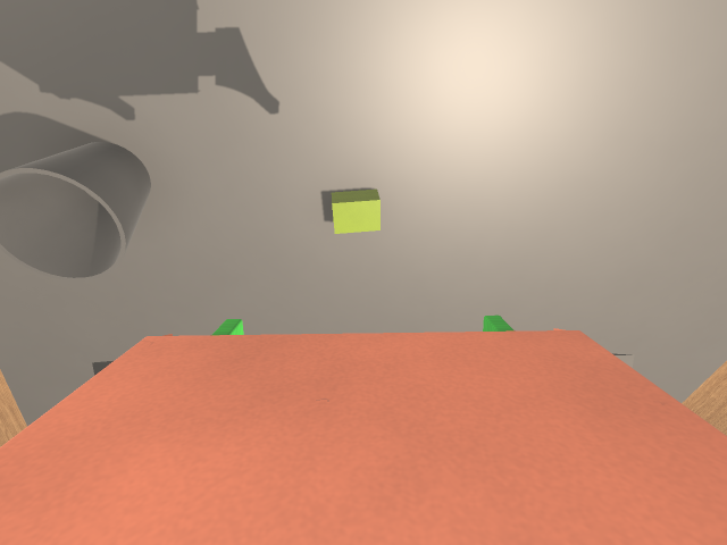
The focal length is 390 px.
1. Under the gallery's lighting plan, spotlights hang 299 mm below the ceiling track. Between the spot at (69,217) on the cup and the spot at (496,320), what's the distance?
That's roughly 338 mm.
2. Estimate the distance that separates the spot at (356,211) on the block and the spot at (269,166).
About 85 mm apart.
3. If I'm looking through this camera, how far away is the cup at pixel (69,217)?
316 mm from the camera.
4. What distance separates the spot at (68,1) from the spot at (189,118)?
It comes to 97 mm.
